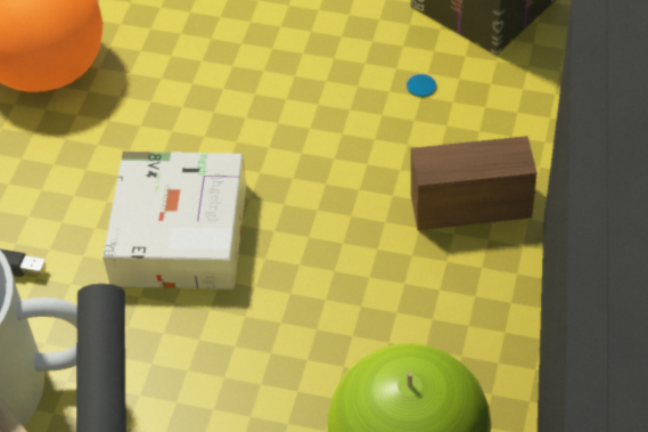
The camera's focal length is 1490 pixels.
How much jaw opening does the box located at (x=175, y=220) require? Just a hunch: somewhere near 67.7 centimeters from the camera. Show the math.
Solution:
Distance ≈ 85.1 cm
Endpoints: (110, 218), (241, 221)
Size in pixels = √((241 − 110)² + (221 − 218)²) = 131 px
Physical size = distance × size in pixels ÷ focal length = 85.1 × 131 ÷ 1490 = 7.5 cm
